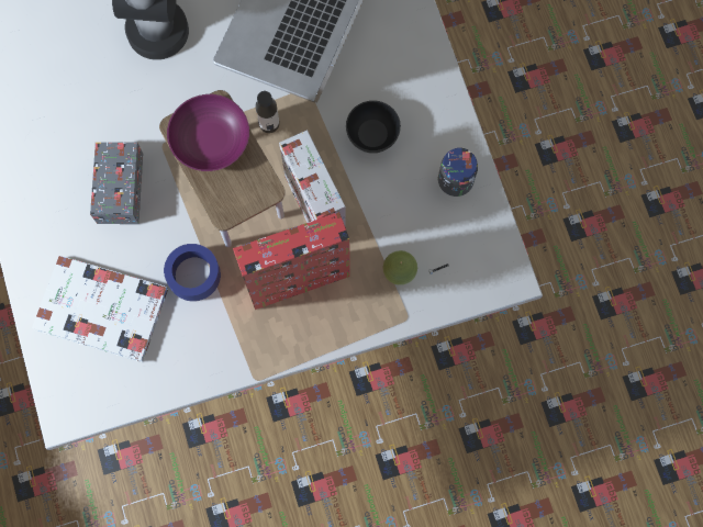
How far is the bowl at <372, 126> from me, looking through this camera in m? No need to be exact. 2.4 m.
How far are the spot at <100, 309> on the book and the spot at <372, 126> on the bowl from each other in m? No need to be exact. 0.7 m.
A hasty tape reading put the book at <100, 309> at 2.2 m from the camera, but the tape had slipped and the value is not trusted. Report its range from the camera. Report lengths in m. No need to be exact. 2.3 m.
